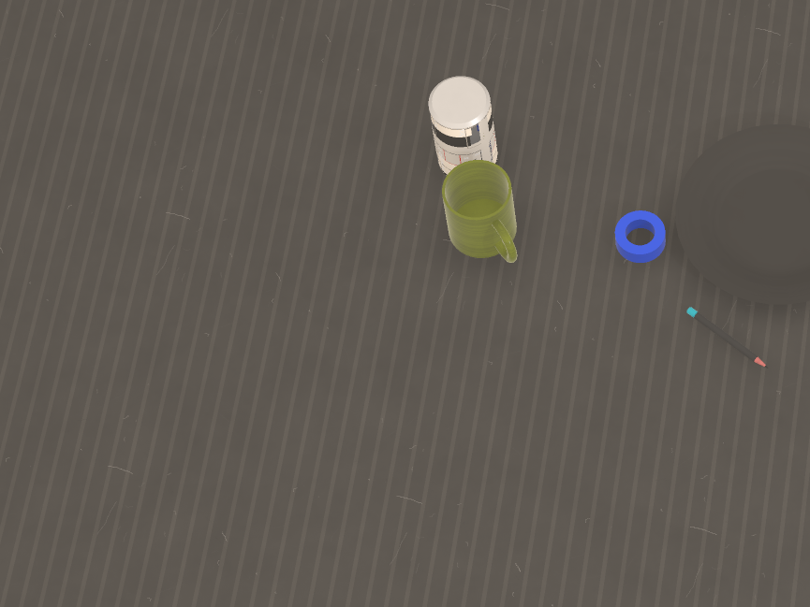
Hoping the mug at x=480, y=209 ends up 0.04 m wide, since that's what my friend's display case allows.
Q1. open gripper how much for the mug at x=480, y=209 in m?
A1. 0.07 m

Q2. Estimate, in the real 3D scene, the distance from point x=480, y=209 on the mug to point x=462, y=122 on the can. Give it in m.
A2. 0.12 m

